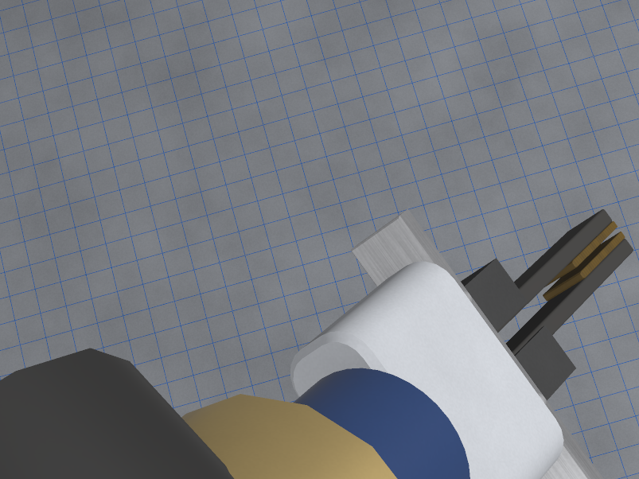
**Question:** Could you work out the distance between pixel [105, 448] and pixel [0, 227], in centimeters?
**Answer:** 65.4

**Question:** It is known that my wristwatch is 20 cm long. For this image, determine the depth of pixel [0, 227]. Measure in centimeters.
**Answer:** 98.2

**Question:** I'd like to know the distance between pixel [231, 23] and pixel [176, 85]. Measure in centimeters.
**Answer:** 4.8

